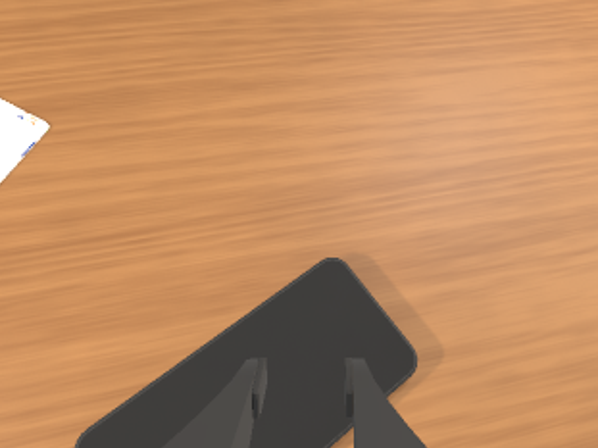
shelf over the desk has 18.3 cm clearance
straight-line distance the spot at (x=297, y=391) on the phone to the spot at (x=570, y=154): 22.3 cm
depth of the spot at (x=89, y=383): 27.7 cm
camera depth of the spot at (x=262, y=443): 26.5 cm
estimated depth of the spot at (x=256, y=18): 36.5 cm
